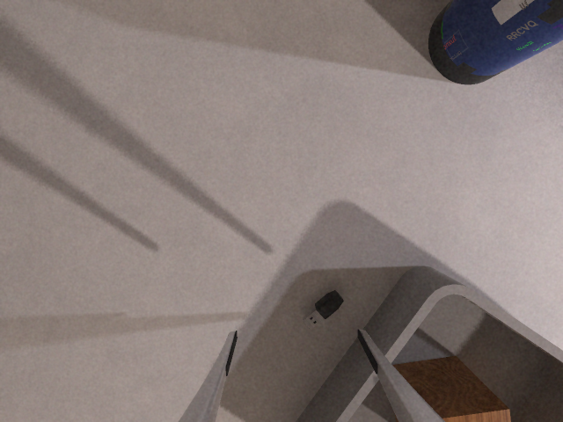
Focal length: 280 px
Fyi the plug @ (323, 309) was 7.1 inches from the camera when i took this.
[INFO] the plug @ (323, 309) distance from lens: 7.1 inches
